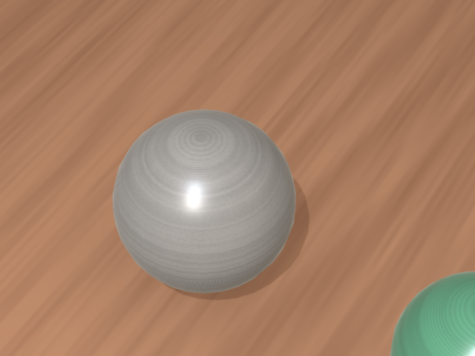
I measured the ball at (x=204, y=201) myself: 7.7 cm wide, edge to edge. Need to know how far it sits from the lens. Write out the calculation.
Physical size = 7.7 cm (your figure)
Endpoints: (134, 259), (274, 142)
Size in the image = sqrt((274 - 134)**2 + (259 - 142)**2) = 182 px
Focal length ~ 1010 px
Depth = focal length * physical size / size in the image = 1010 * 7.7 / 182 = 42.7 cm
